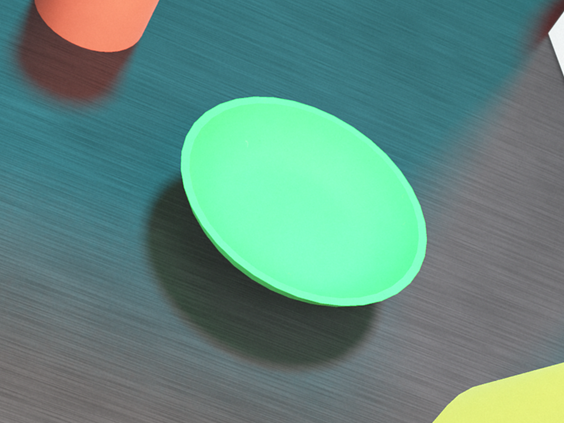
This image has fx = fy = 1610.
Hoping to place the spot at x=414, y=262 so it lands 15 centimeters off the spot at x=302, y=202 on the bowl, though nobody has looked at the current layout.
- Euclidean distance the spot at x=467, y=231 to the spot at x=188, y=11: 14 centimeters.
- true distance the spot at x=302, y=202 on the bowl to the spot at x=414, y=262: 5 centimeters.
